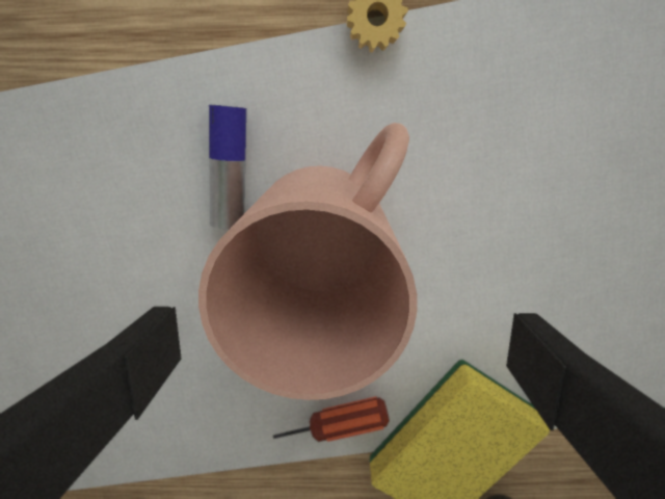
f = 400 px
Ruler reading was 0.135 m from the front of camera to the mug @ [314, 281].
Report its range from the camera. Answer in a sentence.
It's 0.135 m away.
